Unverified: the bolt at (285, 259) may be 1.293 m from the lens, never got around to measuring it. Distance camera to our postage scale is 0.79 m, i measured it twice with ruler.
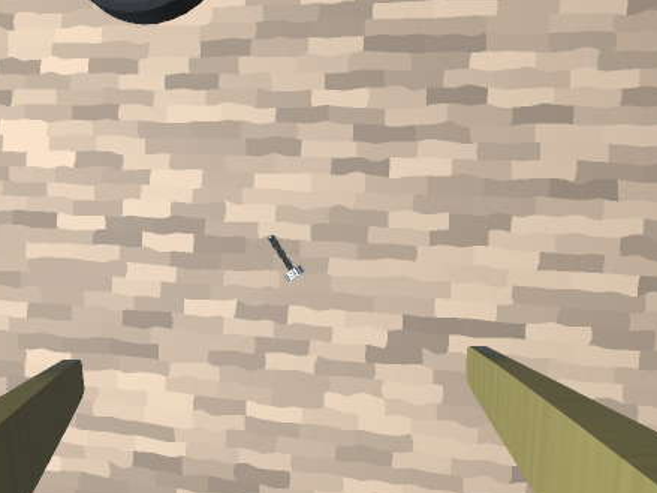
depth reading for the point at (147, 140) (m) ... 0.277
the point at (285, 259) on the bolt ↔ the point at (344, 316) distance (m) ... 0.041
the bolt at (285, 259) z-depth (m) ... 0.267
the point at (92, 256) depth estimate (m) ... 0.281
